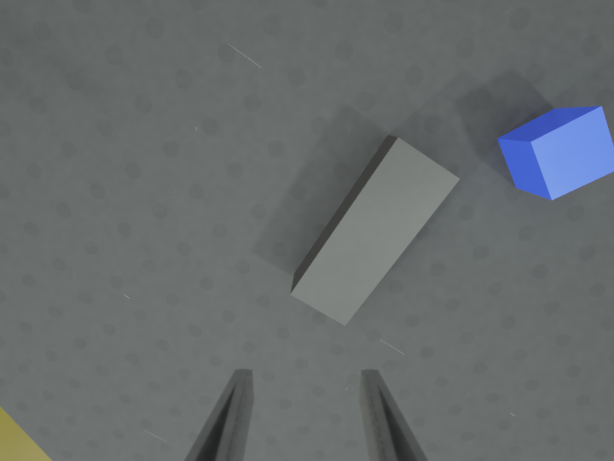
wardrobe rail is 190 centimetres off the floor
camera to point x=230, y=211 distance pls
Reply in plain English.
Relative to the camera, point x=230, y=211 sits at a depth of 22.9 centimetres.

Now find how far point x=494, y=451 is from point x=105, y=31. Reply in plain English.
Point x=105, y=31 and point x=494, y=451 are 42.5 centimetres apart.

